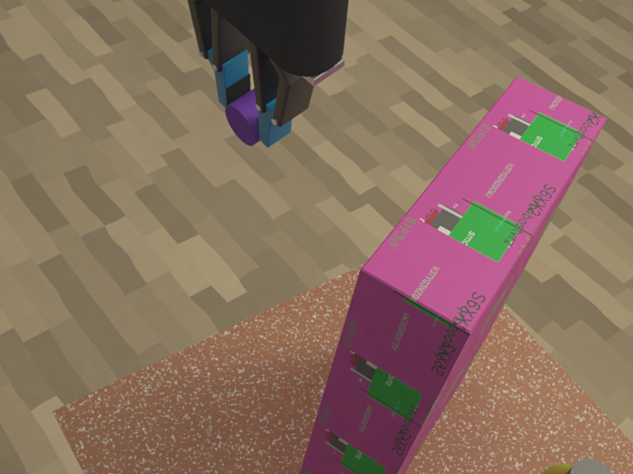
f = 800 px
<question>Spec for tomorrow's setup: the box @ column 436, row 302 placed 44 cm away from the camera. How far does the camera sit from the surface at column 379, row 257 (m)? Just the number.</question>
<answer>0.377</answer>
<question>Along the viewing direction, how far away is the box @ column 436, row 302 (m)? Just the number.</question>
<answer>0.364</answer>
